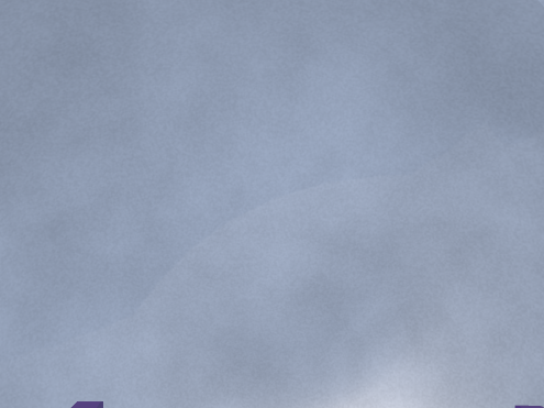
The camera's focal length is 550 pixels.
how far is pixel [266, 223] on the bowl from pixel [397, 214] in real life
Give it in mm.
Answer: About 37 millimetres apart.
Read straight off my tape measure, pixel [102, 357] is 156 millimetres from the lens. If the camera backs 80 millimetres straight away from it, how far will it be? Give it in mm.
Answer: That comes to 236 millimetres.
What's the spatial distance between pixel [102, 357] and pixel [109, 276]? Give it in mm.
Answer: It comes to 23 millimetres.
